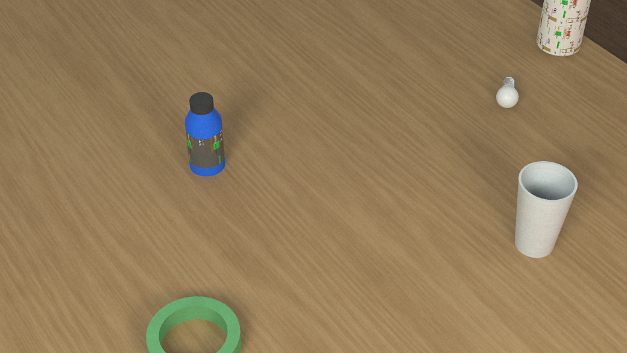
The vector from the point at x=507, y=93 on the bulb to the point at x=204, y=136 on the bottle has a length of 17.1 inches.
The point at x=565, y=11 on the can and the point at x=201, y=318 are 27.6 inches apart.
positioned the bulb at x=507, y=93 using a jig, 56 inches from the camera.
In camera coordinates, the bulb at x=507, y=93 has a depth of 56 inches.
